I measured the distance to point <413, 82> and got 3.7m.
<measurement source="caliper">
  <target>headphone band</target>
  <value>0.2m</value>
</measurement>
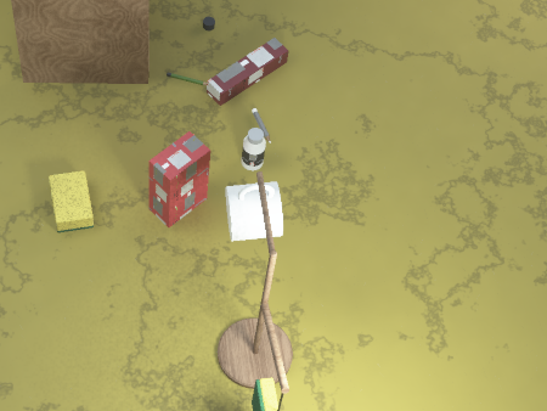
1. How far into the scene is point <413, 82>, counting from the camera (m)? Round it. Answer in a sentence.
The distance from the camera to point <413, 82> is 3.7m.
